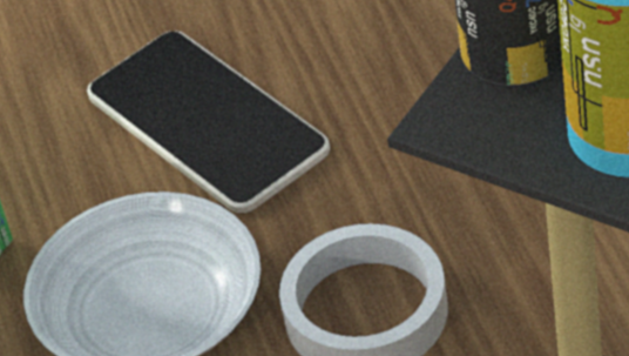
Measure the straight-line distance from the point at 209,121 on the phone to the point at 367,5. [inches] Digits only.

5.7

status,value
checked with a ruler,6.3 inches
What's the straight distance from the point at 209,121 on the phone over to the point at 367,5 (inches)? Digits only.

6.3

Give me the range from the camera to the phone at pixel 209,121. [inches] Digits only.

64.2

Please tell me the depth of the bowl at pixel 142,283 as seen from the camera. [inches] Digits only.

60.6

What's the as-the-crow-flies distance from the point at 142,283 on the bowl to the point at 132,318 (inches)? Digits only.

1.2

